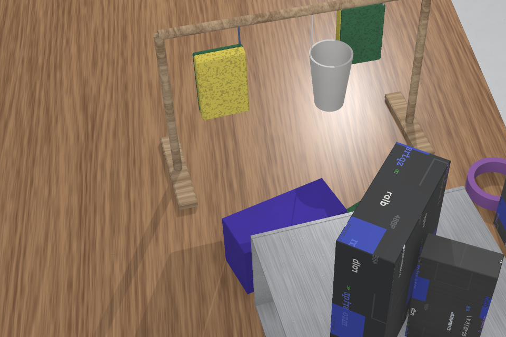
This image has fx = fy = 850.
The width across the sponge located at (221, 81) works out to 7.5 cm.
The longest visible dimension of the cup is 10.9 cm.
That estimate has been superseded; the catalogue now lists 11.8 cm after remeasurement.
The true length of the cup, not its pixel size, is 11.8 cm.
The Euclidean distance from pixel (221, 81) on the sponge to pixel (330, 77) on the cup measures 17.4 cm.
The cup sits 136.3 cm from the camera.
